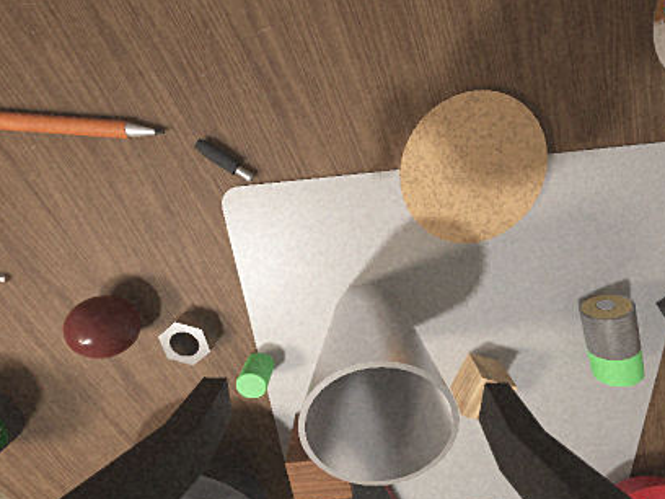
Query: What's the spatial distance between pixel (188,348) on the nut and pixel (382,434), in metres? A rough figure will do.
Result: 0.16m
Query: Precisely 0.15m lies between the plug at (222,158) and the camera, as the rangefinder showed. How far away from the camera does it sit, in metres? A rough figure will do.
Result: 0.15m
